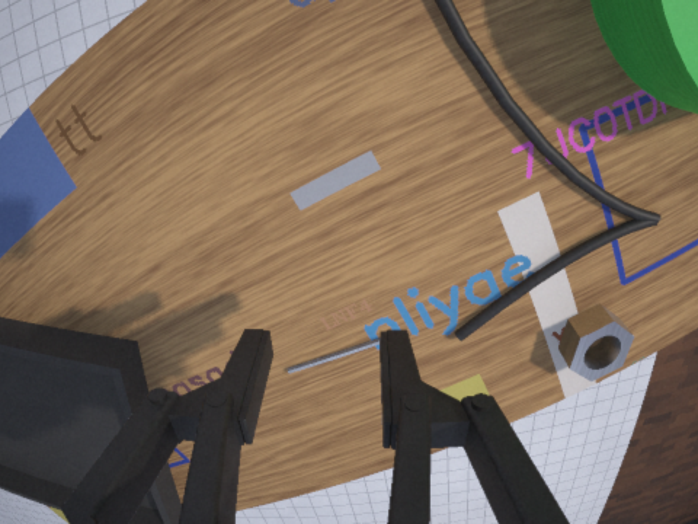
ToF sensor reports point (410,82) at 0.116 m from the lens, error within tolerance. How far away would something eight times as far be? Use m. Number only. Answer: 0.928
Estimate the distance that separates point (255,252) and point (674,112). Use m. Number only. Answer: 0.143
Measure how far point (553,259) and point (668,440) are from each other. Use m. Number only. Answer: 1.432
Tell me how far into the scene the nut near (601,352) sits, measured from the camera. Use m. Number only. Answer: 0.15
